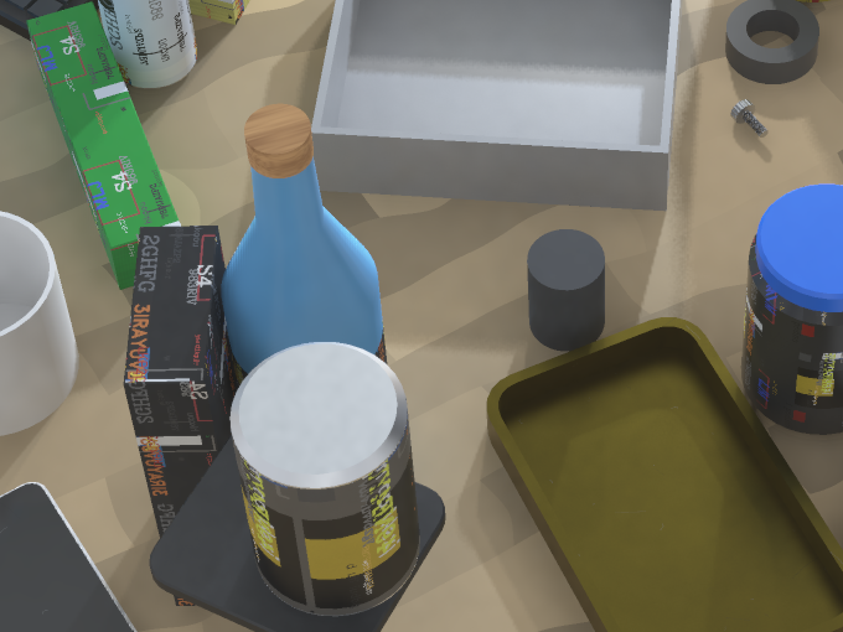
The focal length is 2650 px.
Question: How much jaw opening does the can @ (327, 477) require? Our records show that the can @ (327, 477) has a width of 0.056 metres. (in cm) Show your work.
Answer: Physical span ≈ 5.6 cm (your figure)
Answer: 5.6 cm
